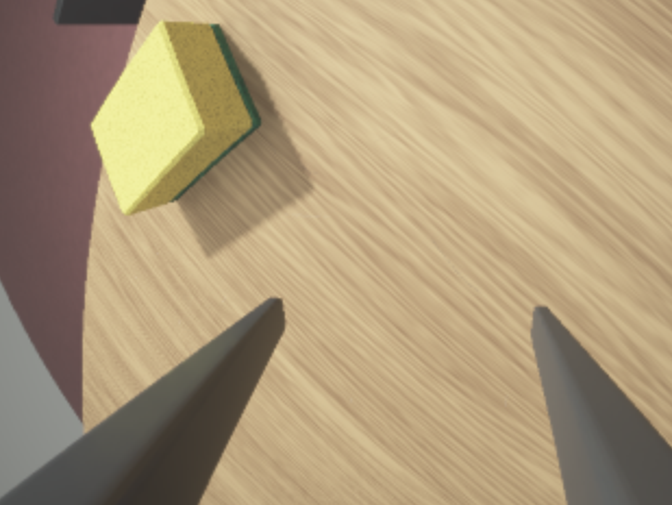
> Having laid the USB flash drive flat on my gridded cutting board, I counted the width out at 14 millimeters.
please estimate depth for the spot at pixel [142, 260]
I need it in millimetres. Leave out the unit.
336
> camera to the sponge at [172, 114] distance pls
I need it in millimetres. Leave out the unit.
204
